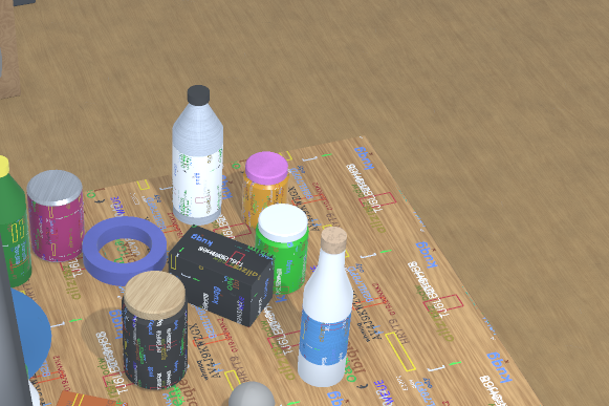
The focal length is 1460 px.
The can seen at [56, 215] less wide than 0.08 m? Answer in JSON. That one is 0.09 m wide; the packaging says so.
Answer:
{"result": false}
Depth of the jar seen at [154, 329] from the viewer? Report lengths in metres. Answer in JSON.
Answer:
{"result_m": 2.21}
